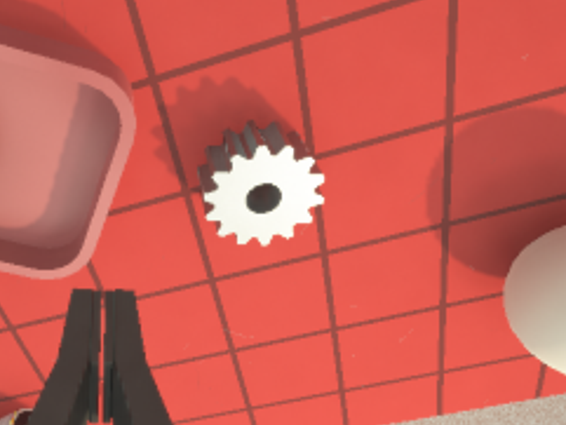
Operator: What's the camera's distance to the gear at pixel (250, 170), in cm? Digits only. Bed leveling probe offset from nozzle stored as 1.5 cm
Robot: 19
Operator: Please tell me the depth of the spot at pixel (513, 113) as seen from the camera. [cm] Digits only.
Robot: 22
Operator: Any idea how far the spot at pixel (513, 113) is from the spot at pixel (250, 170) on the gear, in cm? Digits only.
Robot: 9
